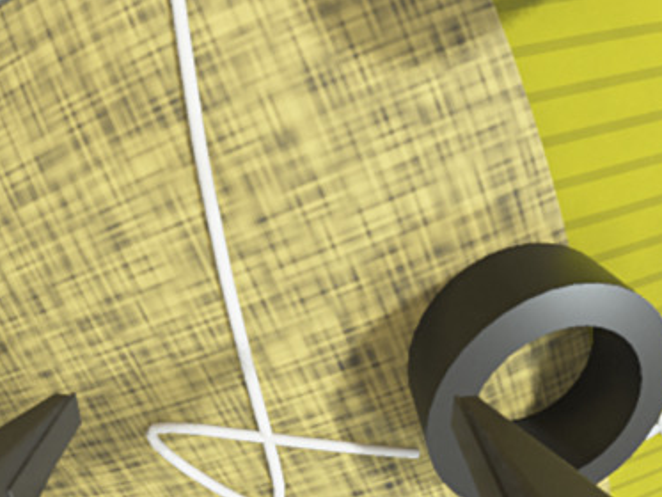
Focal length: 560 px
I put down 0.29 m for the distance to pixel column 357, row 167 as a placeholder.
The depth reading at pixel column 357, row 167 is 0.216 m.
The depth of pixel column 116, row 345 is 0.238 m.
